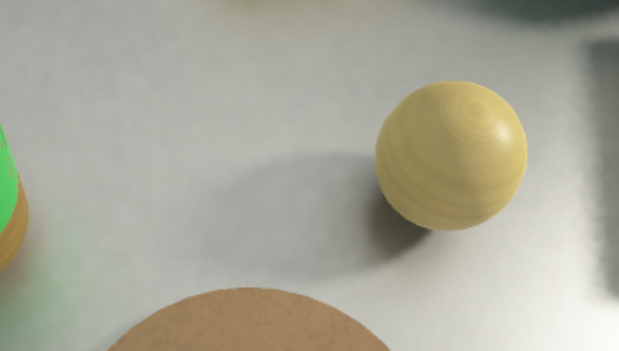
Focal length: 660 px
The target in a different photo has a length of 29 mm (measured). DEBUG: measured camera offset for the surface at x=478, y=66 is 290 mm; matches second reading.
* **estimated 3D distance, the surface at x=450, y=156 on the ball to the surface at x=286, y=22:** 111 mm
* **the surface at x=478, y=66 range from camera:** 290 mm
